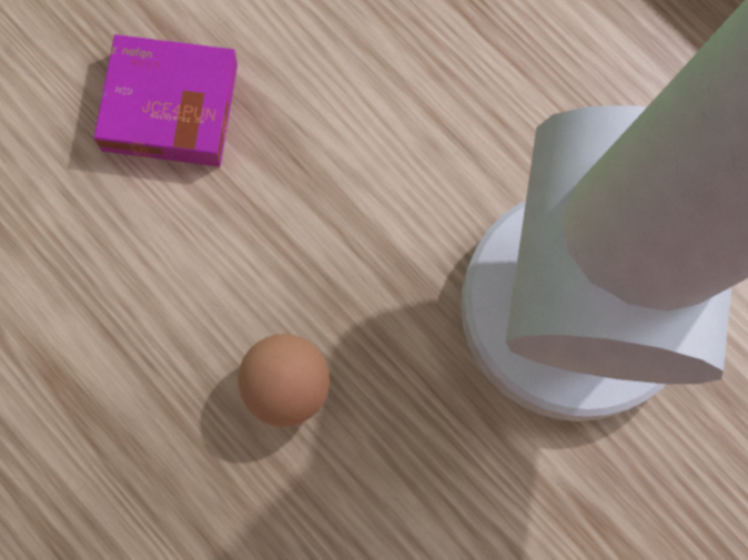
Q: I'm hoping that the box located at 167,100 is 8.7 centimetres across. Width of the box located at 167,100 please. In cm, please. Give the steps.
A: Distance from the camera: about 85.6 cm
Edges: (103, 91), (229, 108)
Size in the image = sqrt((229 - 103)^2 + (108 - 91)^2) = 127 px
Focal length: about 1310 px
Real size = distance from the camera * size in the image / focal length = 85.6 * 127 / 1310 = 8.3 cm
